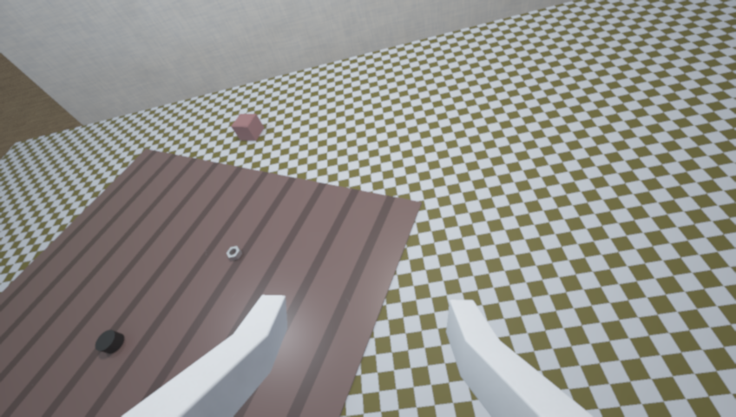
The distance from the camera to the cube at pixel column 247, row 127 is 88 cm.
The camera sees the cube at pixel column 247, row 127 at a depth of 88 cm.
